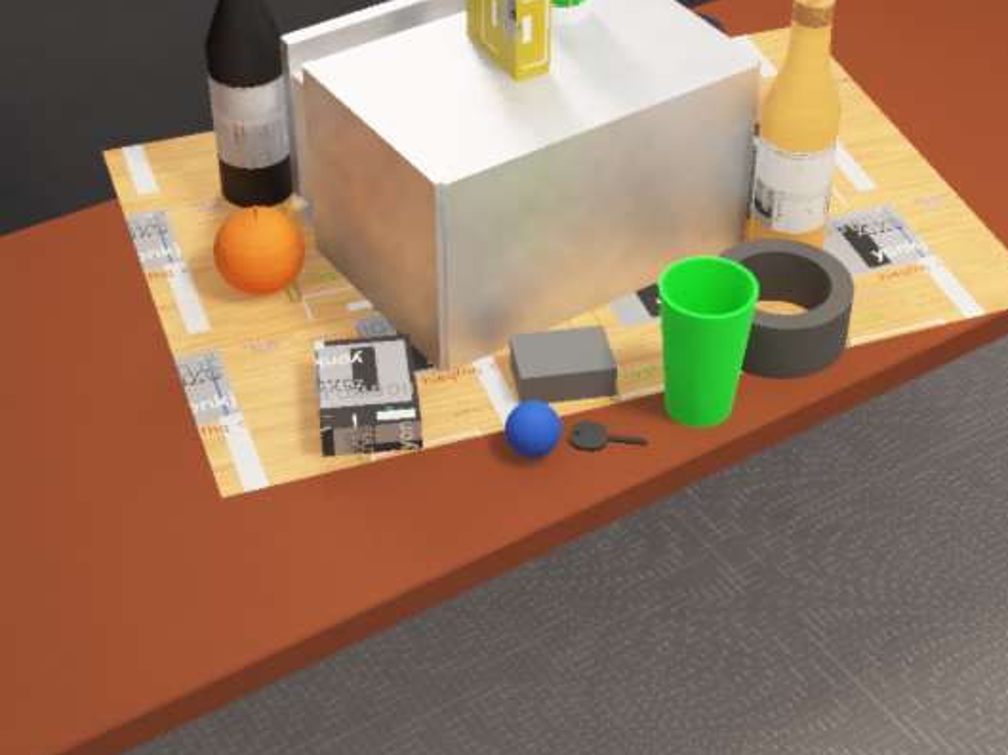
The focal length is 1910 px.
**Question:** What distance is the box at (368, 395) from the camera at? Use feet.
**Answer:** 4.4 ft

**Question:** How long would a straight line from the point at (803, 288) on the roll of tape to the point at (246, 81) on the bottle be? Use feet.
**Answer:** 1.5 ft

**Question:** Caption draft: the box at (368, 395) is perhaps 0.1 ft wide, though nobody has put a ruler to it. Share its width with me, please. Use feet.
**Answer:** 0.2 ft

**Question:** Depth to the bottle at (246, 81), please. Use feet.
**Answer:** 4.9 ft

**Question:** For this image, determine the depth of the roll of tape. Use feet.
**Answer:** 4.8 ft

